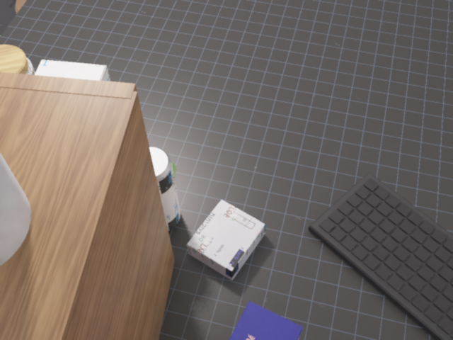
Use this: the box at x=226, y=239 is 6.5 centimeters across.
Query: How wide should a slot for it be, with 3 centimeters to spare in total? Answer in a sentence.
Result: It works out to 9.5 centimeters.
